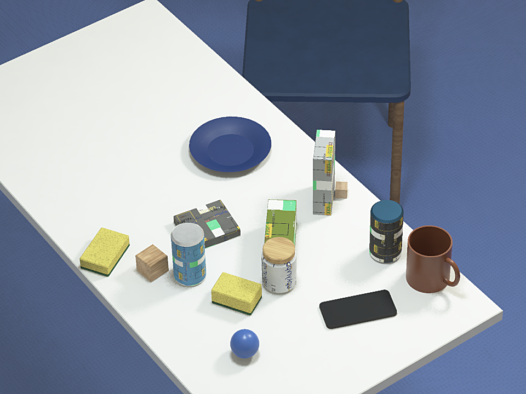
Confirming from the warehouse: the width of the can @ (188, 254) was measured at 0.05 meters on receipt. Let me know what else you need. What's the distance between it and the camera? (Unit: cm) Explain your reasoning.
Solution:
Real size ≈ 5.0 cm (as stated)
Endpoints: (172, 255), (205, 253)
Size in pixels = √((205 - 172)² + (255 - 253)²) = 33 px
Focal length ≈ 1830 px
Depth = focal length · real size / size in pixels = 1830 · 5.0 / 33 = 277.3 cm
